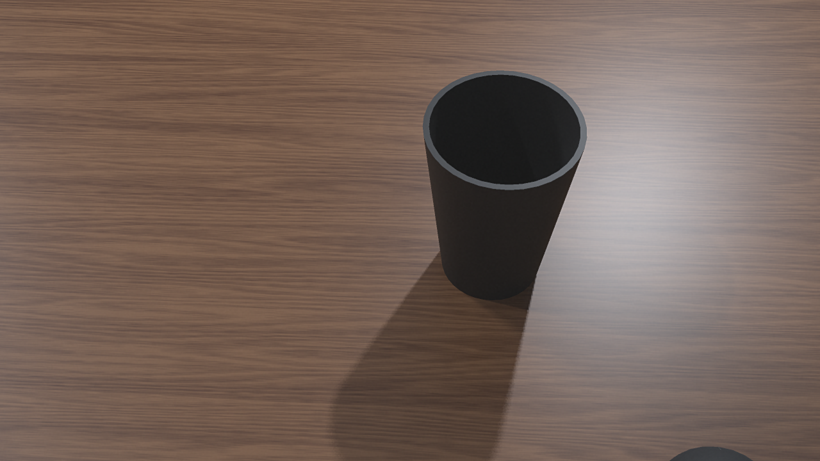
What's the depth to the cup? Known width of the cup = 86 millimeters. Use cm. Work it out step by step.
Physical size ≈ 8.6 cm (from the question)
Edges: (426, 157), (561, 208)
Size in the image = √((561 − 426)² + (208 − 157)²) = 144 px
Focal length ≈ 980 px
Depth = focal length × physical size / size in the image = 980 × 8.6 / 144 = 58.5 cm
